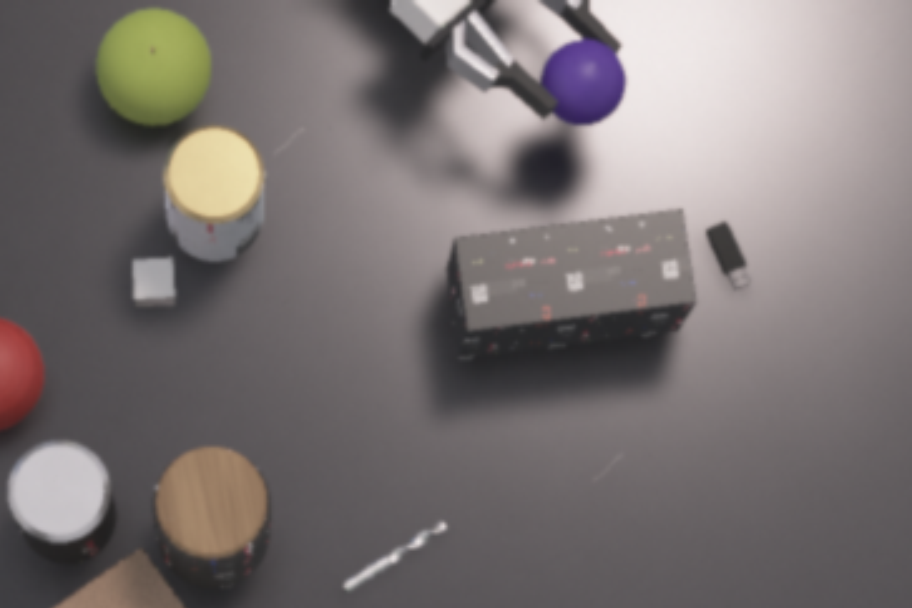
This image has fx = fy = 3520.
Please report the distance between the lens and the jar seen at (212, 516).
224cm
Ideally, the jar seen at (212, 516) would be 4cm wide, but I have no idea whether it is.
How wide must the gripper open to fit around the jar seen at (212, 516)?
7cm
